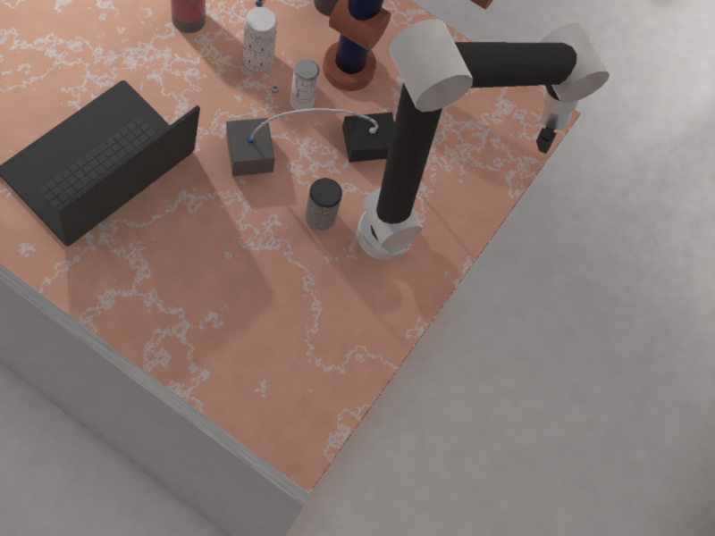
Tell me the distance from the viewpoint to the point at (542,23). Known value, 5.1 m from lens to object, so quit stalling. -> 5.1 m
